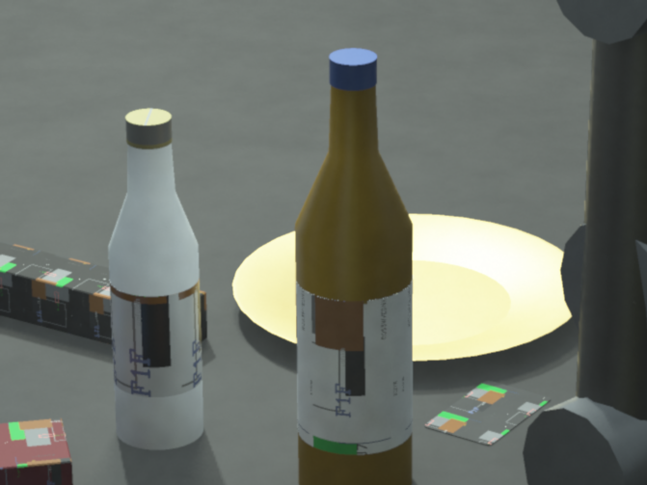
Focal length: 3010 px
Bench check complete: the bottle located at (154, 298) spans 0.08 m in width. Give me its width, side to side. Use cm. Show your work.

Physical size ~ 8.0 cm (from the question)
Answer: 8.0 cm
